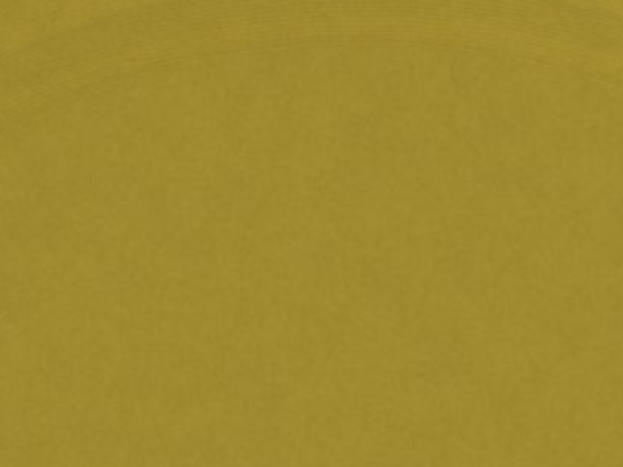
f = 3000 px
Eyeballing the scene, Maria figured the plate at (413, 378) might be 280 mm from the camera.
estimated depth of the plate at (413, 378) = 294 mm.
